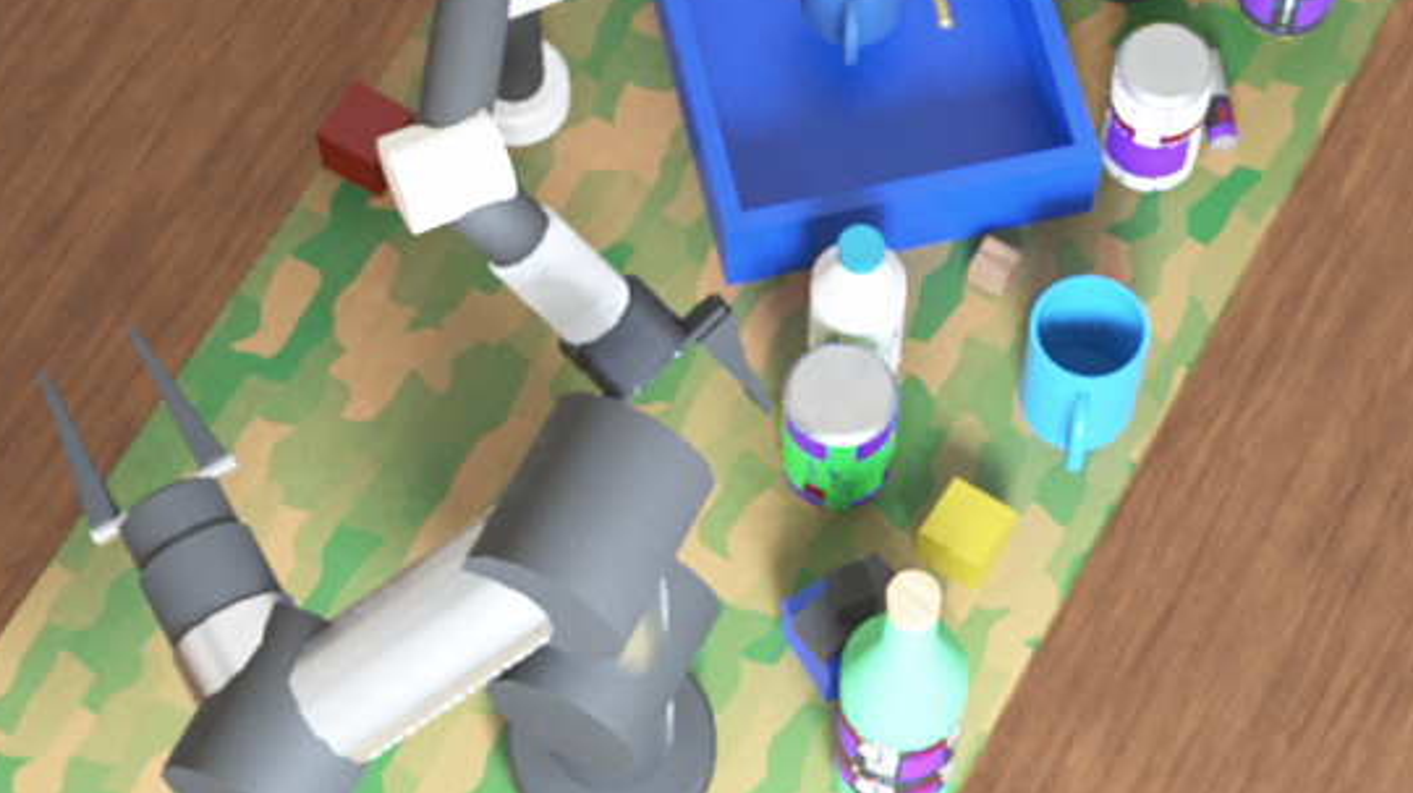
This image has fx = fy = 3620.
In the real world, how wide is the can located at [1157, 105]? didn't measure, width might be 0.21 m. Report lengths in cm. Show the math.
Distance ≈ 242.6 cm
Edge pixels: (1110, 96), (1202, 117)
Size in pixels = √((1202 - 1110)² + (117 - 96)²) = 94 px
Actual size = distance × size in pixels / focal length = 242.6 × 94 / 3620 = 6.3 cm
